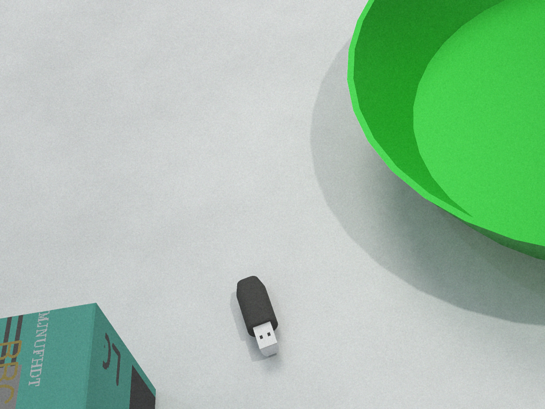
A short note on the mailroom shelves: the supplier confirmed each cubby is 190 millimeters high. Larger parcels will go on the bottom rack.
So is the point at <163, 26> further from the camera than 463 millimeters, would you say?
Yep
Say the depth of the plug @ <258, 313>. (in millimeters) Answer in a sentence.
The plug @ <258, 313> has a depth from the camera of 398 millimeters.
